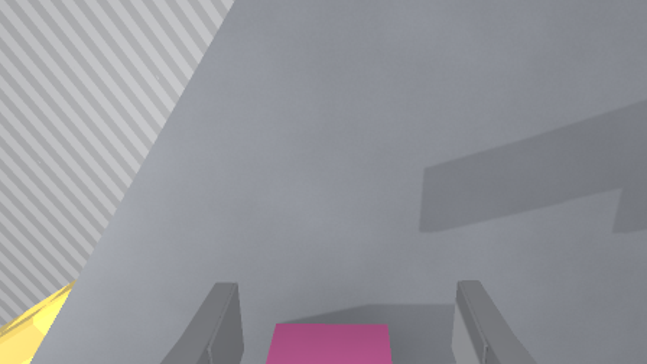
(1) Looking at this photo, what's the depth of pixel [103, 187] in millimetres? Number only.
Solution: 860
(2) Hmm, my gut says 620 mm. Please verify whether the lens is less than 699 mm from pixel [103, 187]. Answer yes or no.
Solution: No
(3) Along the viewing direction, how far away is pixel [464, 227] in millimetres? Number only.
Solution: 167
